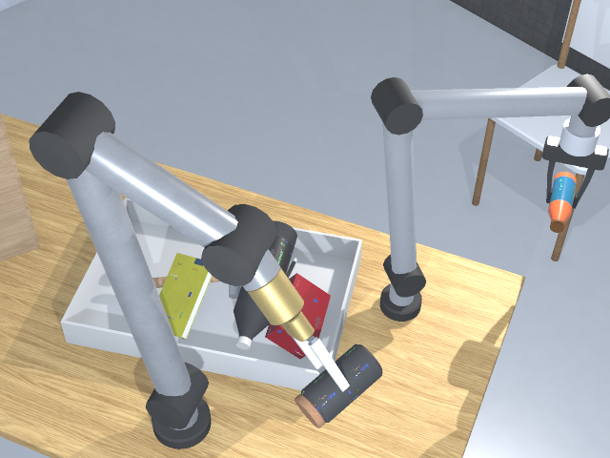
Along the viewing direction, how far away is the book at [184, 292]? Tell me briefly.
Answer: The depth is 2.1 meters.
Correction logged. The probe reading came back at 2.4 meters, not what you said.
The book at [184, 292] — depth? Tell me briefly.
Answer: That's 2.4 meters.
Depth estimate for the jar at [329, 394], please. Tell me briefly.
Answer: The camera is 1.85 meters from the jar at [329, 394].
